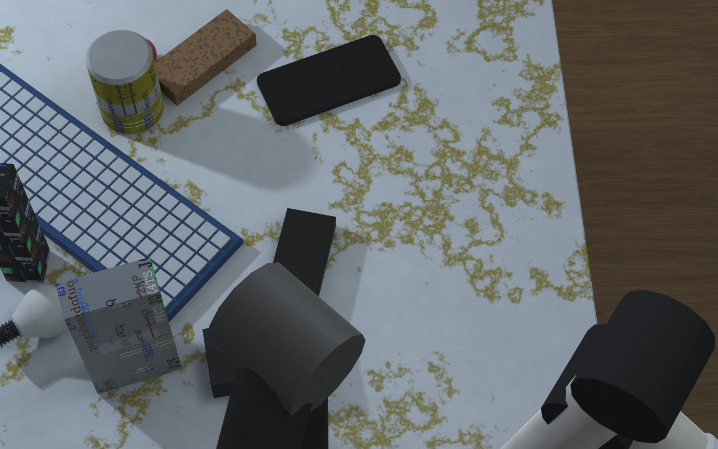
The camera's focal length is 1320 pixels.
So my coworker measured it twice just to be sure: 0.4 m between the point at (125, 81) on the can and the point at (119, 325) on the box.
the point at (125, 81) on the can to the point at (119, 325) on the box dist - 0.4 m.
